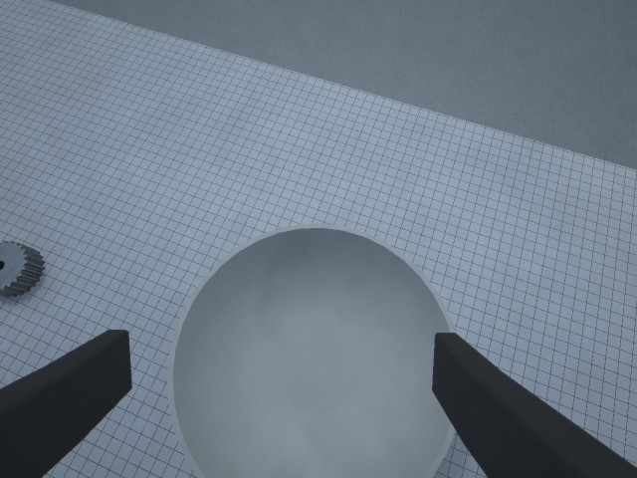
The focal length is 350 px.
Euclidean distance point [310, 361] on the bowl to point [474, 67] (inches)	53.9
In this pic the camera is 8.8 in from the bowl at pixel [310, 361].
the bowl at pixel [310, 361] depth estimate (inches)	8.8
